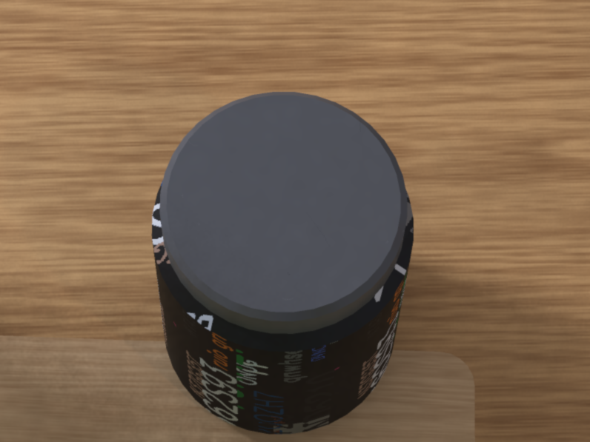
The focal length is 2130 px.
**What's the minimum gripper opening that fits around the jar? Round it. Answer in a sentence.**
In reality, the jar is 0.07 metres wide.

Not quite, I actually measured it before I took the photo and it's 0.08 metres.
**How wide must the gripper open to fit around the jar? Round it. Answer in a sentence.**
The true width of the jar is 0.08 metres.

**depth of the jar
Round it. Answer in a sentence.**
The distance between the lens and the jar is 0.65 metres.

